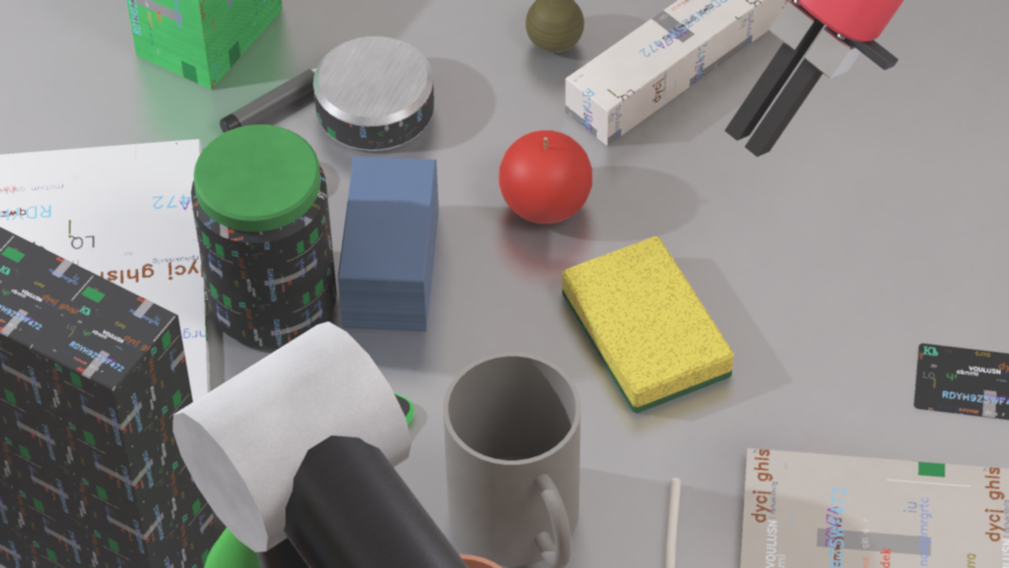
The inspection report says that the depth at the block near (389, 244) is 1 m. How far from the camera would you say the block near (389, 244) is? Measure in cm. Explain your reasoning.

Depth = 100.0 cm (from the question)
So the depth is 100.0 cm.
